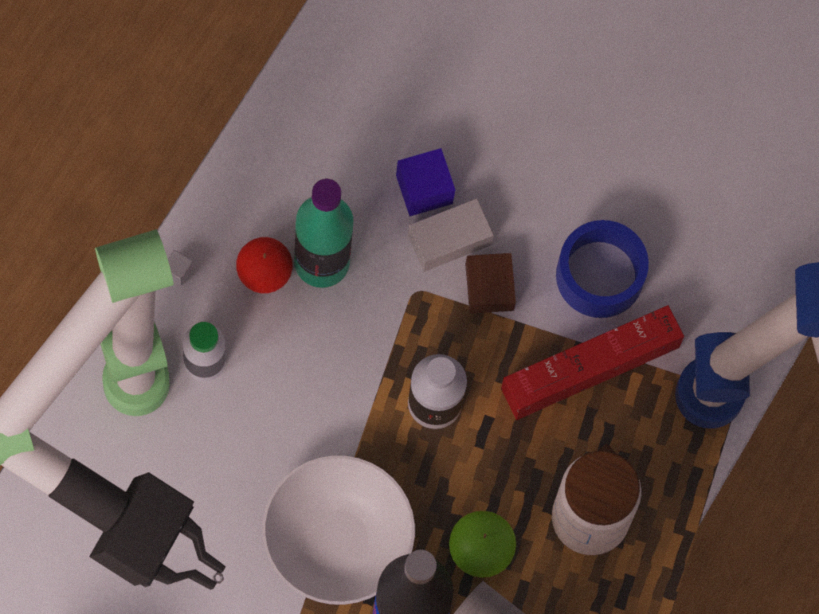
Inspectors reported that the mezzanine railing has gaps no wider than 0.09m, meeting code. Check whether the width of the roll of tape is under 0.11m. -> yes
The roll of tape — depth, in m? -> about 3.86m
